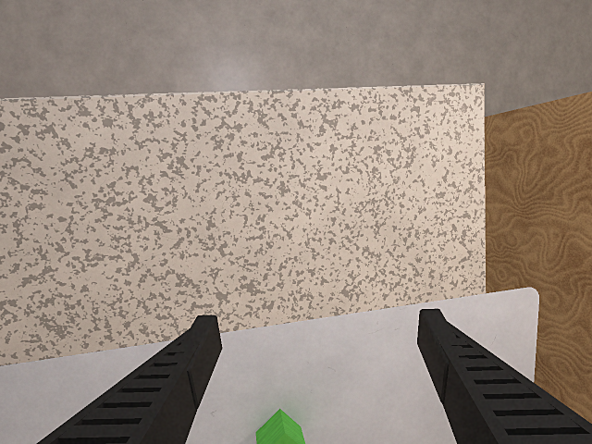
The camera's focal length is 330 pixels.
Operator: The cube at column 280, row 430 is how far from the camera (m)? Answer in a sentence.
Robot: It's 0.275 meters away.
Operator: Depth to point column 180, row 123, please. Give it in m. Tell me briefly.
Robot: Around 0.252 meters.
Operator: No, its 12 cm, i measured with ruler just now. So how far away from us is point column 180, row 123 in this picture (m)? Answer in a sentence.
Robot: It's 0.12 meters away.
